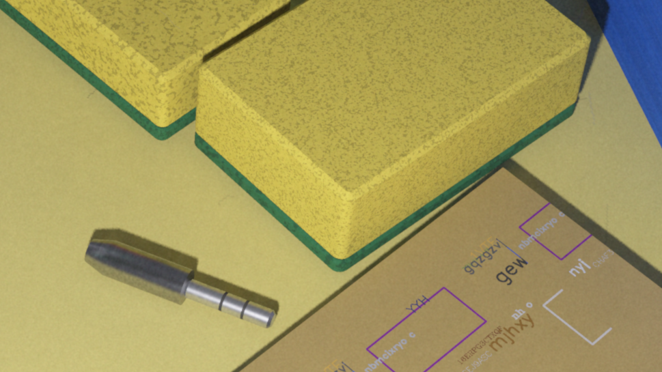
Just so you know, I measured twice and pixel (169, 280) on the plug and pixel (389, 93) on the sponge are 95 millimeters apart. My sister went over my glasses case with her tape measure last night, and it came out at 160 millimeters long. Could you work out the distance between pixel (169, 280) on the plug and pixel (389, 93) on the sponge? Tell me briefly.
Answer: The answer is 95 millimeters.
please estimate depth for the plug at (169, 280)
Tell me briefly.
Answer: 754 millimeters from the camera.
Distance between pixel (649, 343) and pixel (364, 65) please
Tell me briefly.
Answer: It comes to 130 millimeters.
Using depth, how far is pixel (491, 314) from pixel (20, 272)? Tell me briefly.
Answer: It comes to 152 millimeters.
